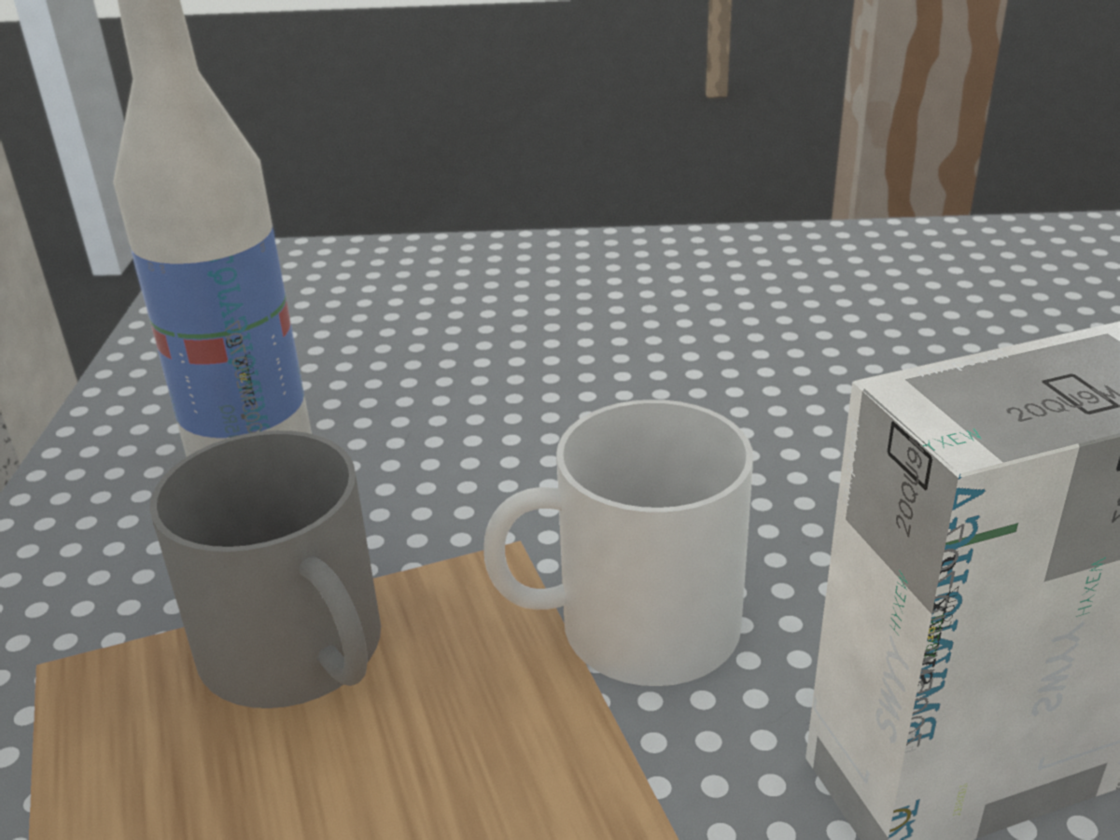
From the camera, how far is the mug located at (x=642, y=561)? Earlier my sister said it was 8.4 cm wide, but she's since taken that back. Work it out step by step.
Real size ≈ 11.8 cm
Endpoints: (487, 530), (745, 549)
Size in the image = √((745 - 487)² + (549 - 530)²) = 259 px
Focal length ≈ 1120 px
Depth = focal length × real size / size in the image = 1120 × 11.8 / 259 = 51.0 cm
